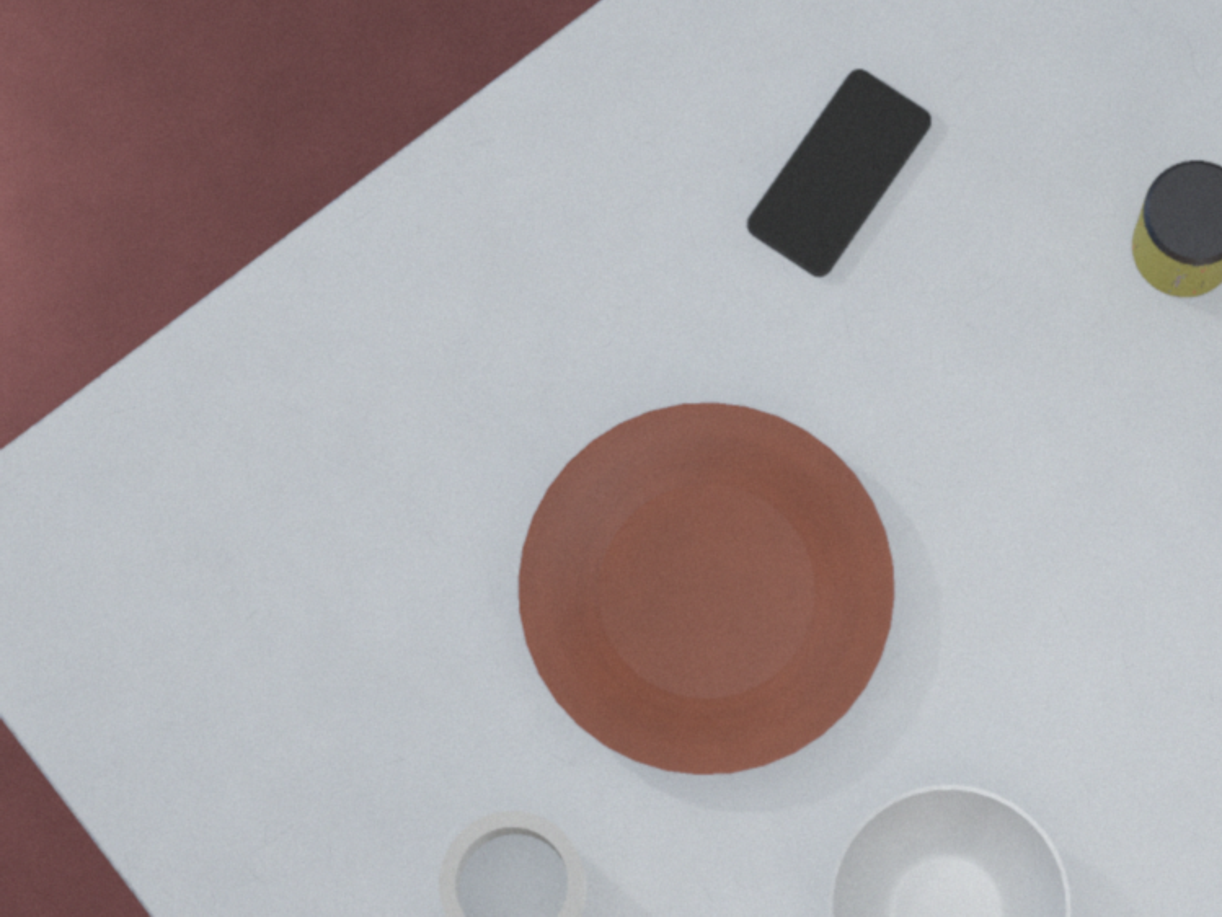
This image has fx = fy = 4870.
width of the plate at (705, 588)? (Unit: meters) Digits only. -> 0.26
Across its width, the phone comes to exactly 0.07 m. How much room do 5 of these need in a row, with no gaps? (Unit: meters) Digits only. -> 0.35
